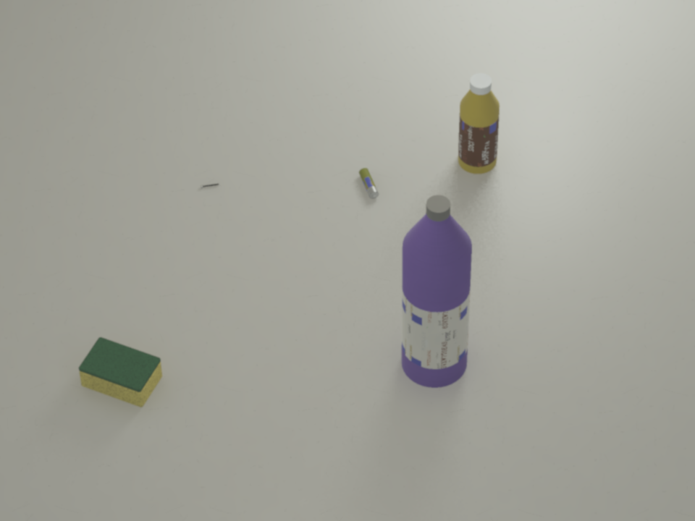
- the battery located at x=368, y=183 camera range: 10.7ft
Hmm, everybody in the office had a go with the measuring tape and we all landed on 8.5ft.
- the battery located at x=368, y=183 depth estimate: 8.5ft
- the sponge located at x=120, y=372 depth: 7.8ft
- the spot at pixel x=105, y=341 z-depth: 7.9ft
